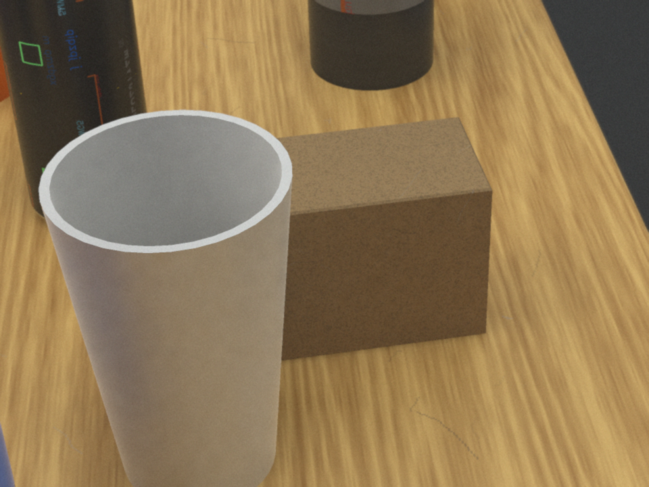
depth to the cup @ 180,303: 392 millimeters.
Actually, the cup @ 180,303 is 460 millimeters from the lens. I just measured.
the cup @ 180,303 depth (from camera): 460 millimeters.
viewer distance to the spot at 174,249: 445 millimeters.
